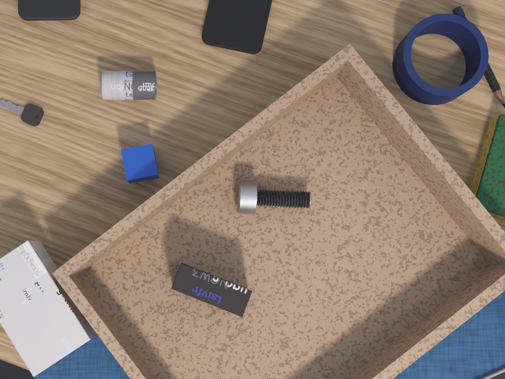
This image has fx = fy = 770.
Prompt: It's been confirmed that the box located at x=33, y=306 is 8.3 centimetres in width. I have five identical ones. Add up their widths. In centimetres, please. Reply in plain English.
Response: It works out to 41.5 centimetres.

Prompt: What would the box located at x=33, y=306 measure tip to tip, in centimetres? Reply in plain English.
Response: 13.6 centimetres.

